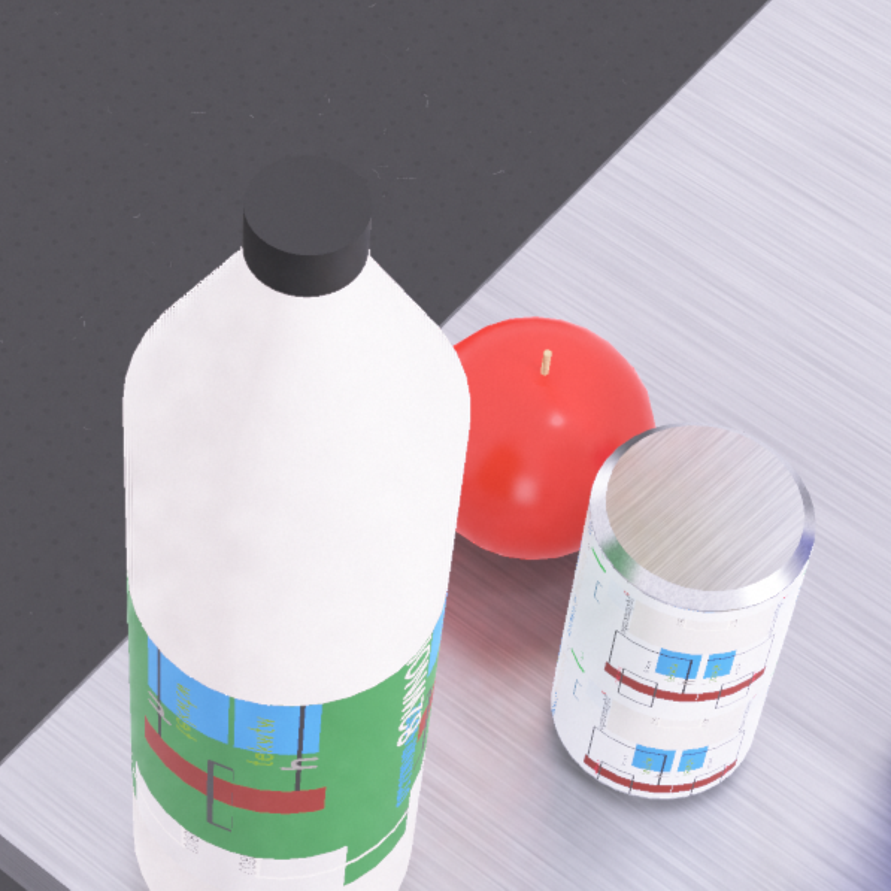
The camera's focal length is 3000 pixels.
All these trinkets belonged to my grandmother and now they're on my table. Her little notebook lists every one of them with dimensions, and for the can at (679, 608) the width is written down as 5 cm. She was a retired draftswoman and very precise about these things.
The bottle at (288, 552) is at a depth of 58 cm.
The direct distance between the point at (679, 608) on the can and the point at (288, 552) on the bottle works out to 13 cm.
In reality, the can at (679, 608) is 5 cm wide.
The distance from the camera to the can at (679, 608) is 68 cm.
